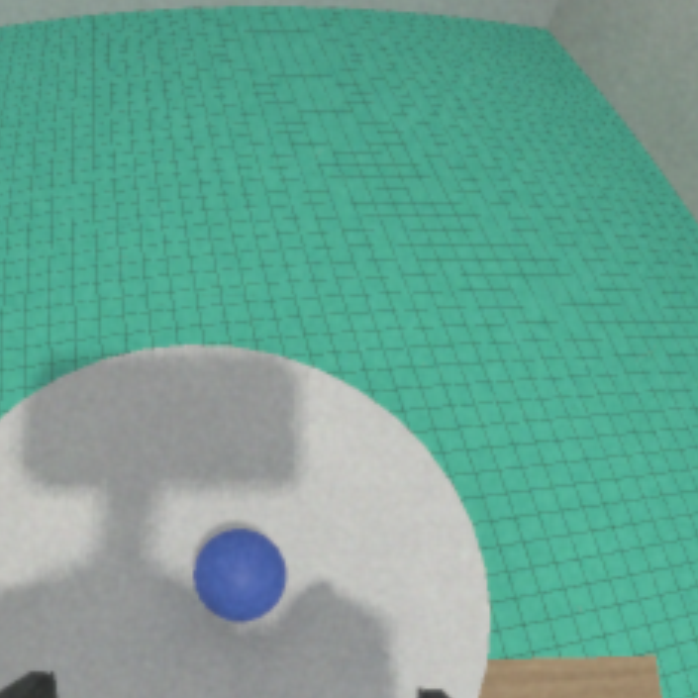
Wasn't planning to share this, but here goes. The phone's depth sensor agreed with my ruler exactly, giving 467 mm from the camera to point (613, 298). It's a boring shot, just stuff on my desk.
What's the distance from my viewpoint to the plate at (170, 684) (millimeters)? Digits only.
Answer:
267
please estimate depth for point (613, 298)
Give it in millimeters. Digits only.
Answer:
467
